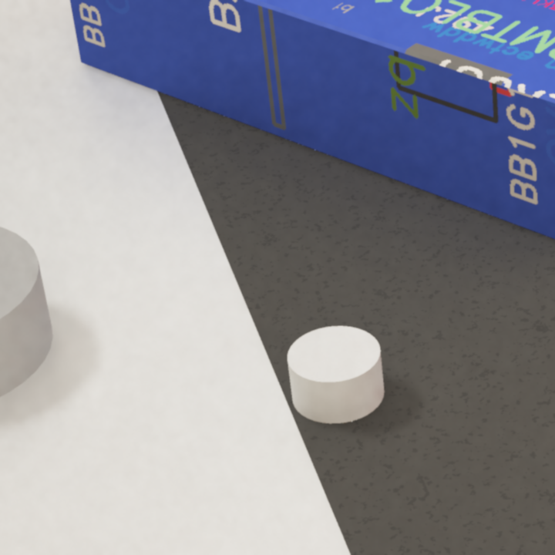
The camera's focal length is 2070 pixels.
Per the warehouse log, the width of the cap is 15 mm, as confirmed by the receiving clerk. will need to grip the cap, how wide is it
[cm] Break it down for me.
Actual size = 1.5 cm, as given
No estimate is needed, so the answer is 1.5 cm.
